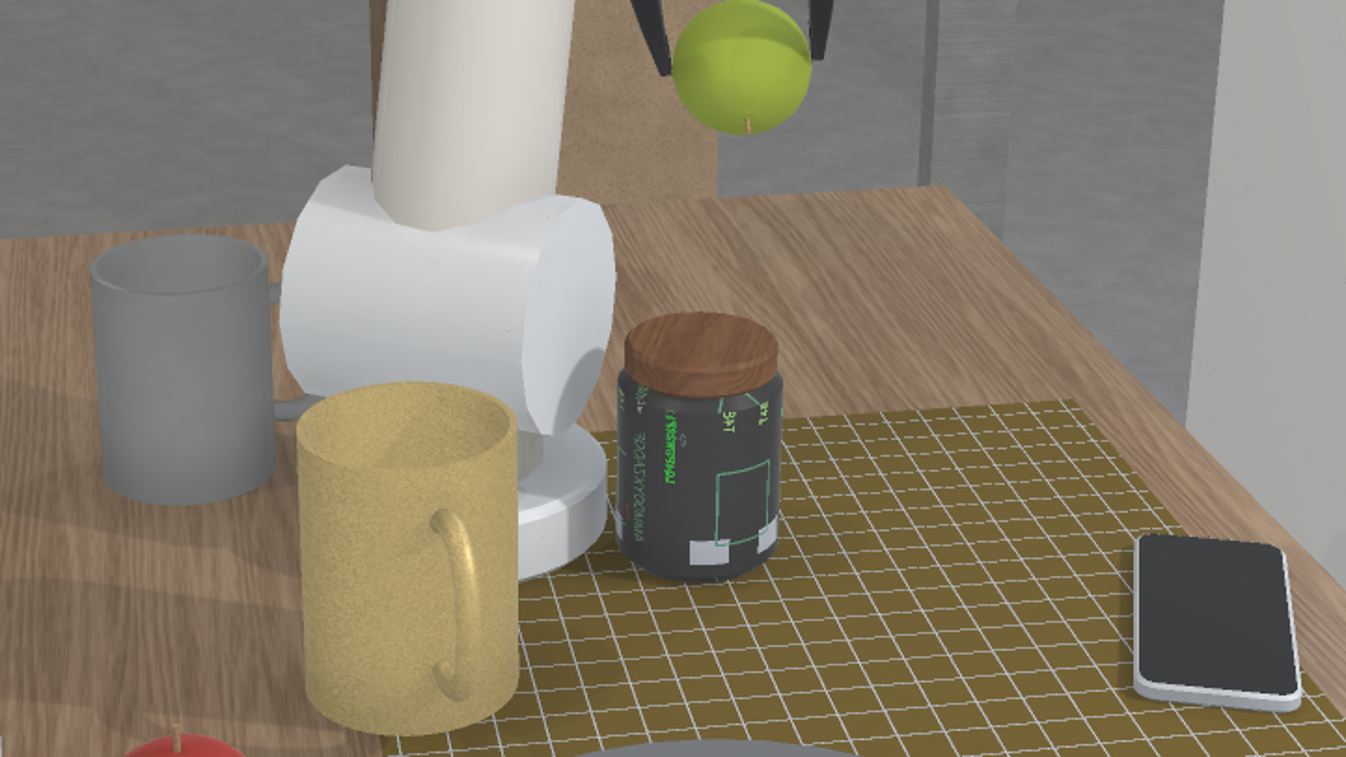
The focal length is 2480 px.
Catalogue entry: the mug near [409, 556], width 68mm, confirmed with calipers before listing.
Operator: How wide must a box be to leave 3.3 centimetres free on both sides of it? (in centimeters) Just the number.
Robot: 13.4
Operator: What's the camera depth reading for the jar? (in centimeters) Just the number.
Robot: 86.7
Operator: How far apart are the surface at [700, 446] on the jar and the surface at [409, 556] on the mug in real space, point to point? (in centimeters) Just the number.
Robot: 13.5
